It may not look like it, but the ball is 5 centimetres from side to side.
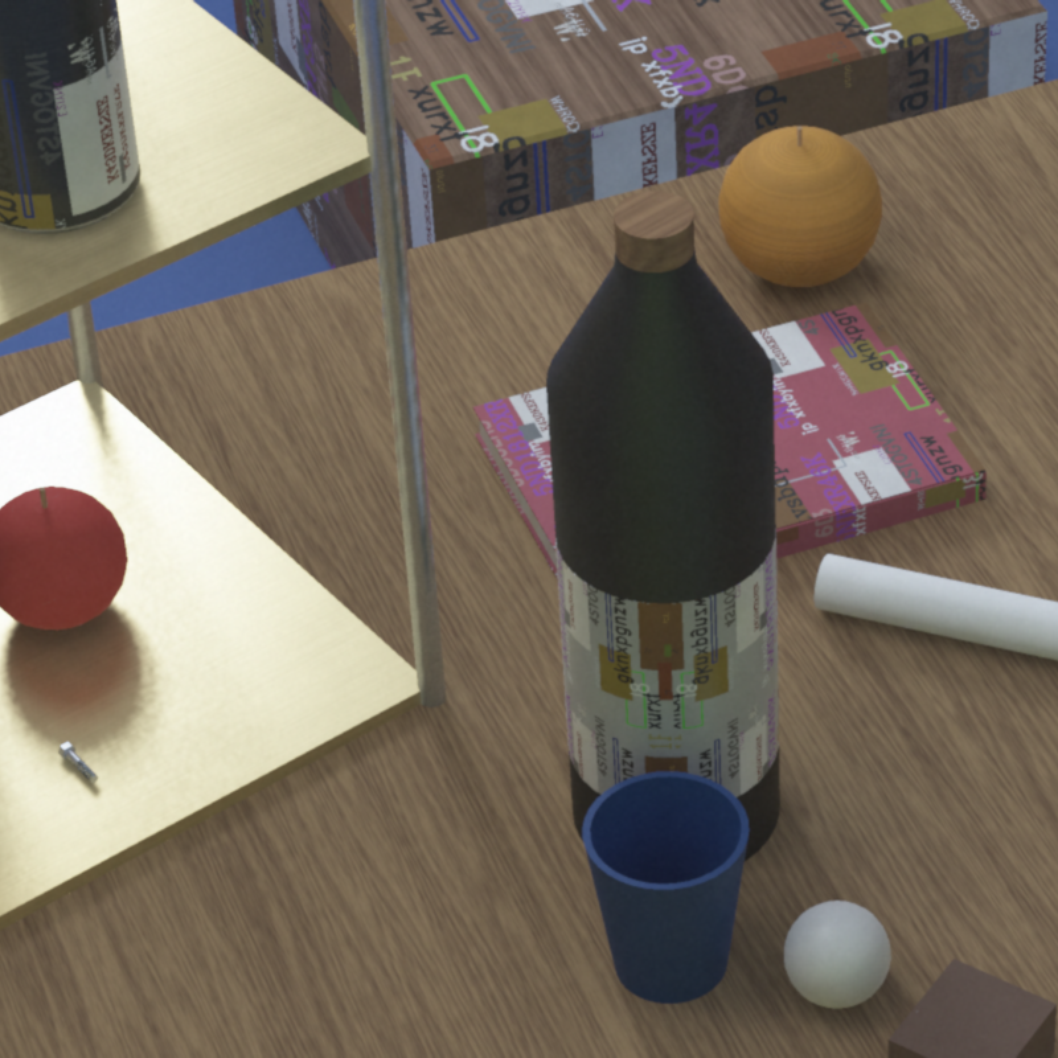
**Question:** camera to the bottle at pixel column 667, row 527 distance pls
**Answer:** about 190 centimetres

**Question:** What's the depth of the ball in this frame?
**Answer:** about 196 centimetres

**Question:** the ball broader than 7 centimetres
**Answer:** no

